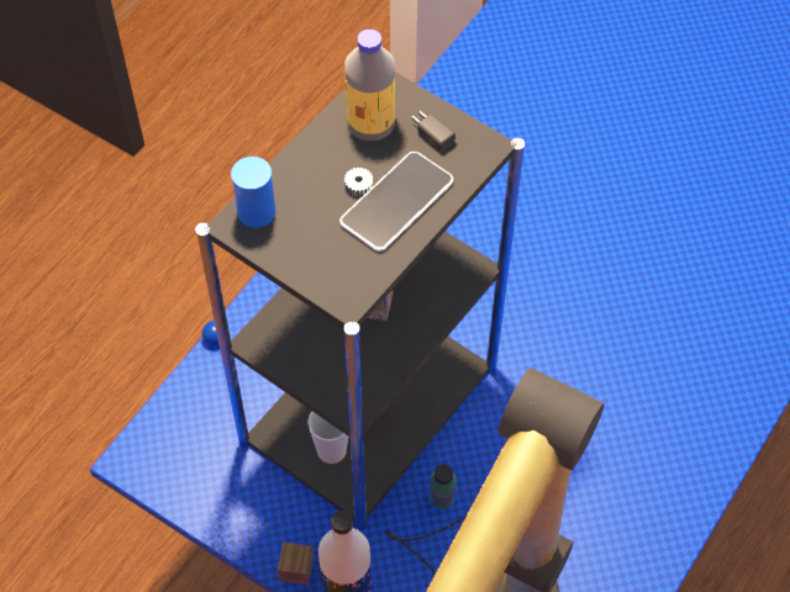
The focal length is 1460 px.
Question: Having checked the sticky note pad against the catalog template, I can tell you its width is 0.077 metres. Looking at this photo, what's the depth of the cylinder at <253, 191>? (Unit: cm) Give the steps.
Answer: Actual span ≈ 4.7 cm
Opposite edges: (235, 194), (271, 189)
Apparent span = √((271 - 235)² + (194 - 189)²) = 36 px
Distance from the camera = focal length × actual span / apparent span = 1460 × 4.7 / 36 = 190.6 cm
